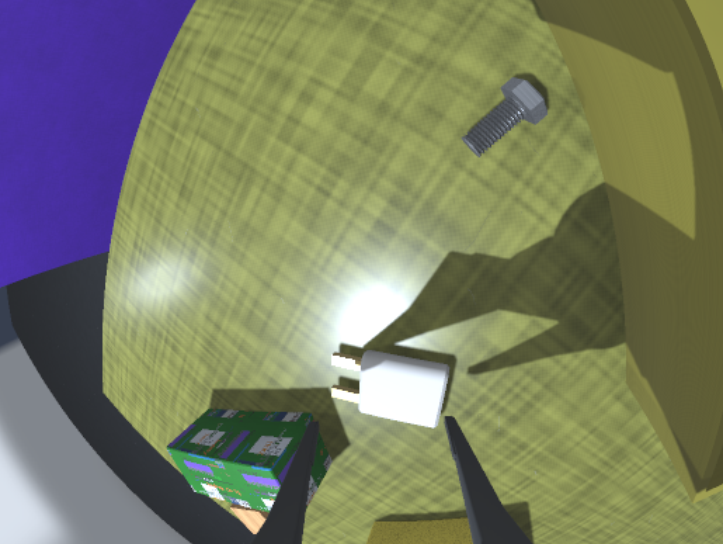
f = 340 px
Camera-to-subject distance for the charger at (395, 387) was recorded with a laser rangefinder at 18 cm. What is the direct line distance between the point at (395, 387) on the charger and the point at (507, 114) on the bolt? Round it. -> It comes to 15 cm.
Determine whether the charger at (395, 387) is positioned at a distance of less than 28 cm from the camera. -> yes
